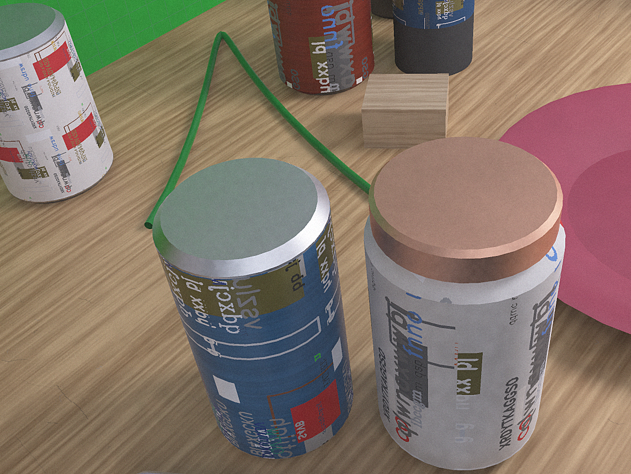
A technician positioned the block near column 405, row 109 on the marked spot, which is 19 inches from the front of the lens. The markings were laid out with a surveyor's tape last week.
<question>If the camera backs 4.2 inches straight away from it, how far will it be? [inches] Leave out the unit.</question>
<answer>23.2</answer>
